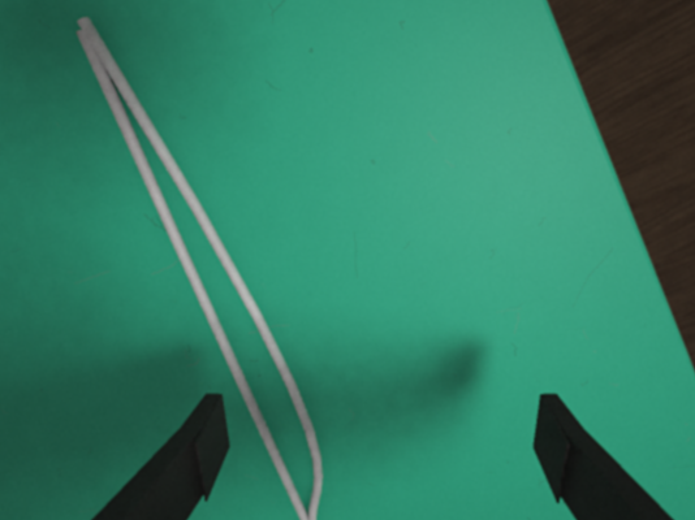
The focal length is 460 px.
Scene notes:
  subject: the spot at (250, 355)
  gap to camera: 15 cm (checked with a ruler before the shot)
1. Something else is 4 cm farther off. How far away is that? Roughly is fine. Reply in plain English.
That comes to 19 cm.
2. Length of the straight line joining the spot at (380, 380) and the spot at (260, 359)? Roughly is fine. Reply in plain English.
As the crow flies, the spot at (380, 380) to the spot at (260, 359) is 4 cm.
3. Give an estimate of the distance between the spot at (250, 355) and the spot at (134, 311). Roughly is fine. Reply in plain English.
Measured point to point, the spot at (250, 355) and the spot at (134, 311) are 4 cm apart.
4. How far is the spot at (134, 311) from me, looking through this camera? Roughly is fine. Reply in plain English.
In camera coordinates, the spot at (134, 311) has a depth of 15 cm.
